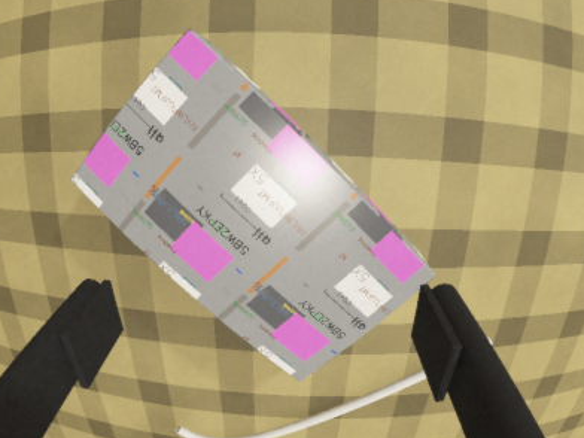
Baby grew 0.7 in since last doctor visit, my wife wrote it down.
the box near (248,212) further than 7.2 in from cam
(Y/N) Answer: N
